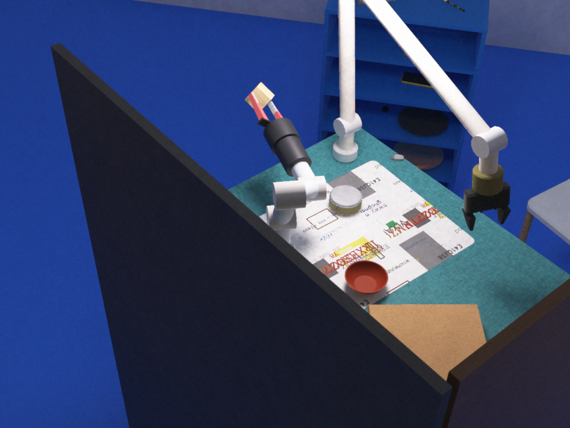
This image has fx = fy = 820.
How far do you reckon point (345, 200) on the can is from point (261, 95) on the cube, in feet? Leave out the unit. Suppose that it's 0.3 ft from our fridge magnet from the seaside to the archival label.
1.1
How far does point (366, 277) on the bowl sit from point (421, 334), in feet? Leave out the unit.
0.8
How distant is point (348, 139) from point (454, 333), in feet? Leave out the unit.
2.2
